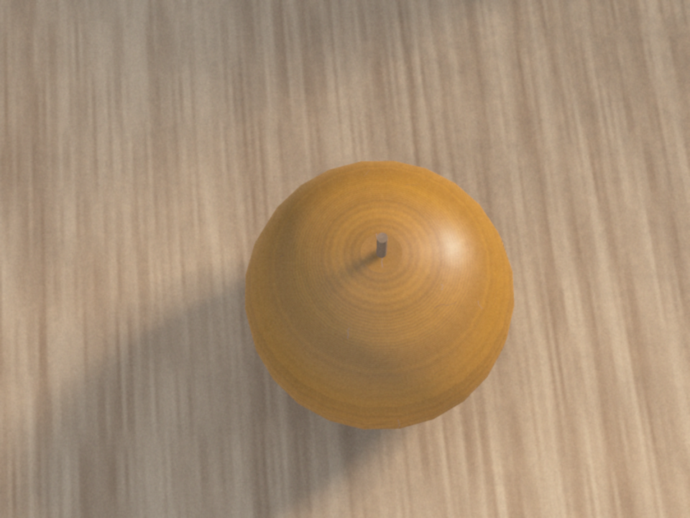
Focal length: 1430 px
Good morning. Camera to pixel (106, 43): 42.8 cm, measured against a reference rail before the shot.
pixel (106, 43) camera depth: 42.8 cm
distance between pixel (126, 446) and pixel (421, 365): 9.5 cm
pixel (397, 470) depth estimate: 38.4 cm
